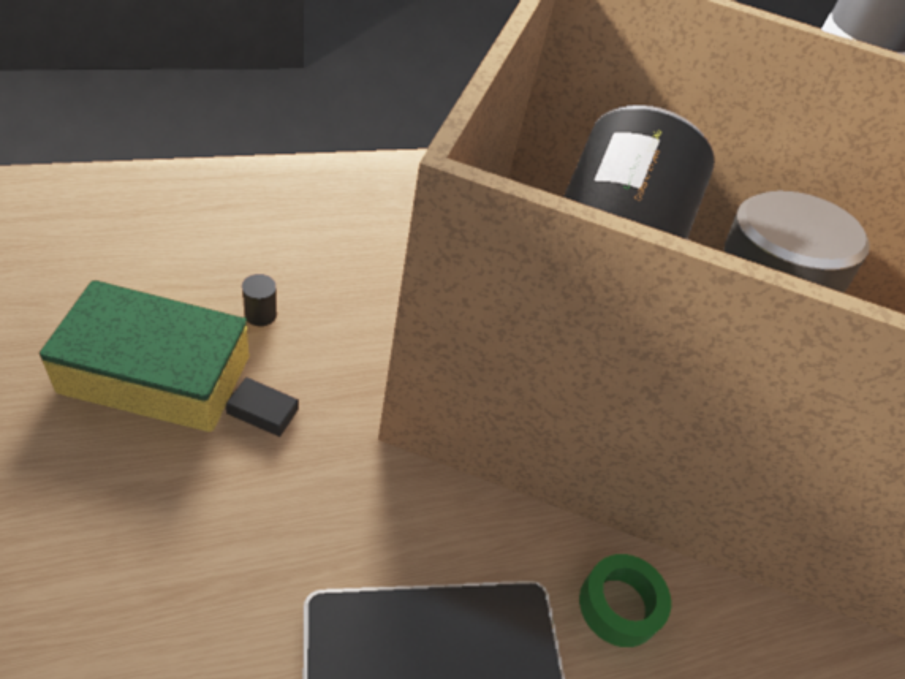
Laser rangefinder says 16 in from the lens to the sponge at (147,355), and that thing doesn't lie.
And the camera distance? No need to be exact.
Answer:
16 in
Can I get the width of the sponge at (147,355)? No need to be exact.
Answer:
3 in
